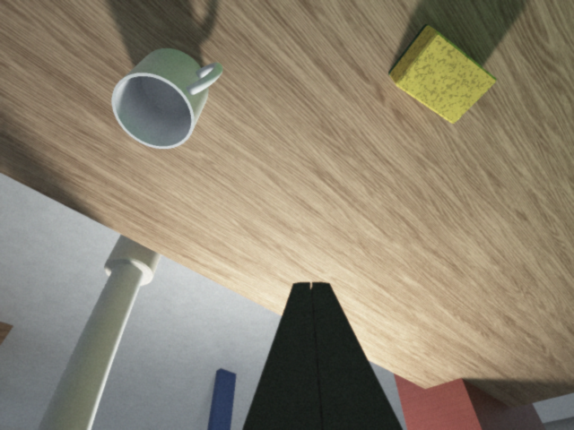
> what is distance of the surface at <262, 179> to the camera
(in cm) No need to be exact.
50 centimetres.
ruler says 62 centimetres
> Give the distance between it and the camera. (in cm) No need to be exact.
62 centimetres.
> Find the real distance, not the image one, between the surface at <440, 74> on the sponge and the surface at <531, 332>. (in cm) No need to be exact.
98 centimetres.
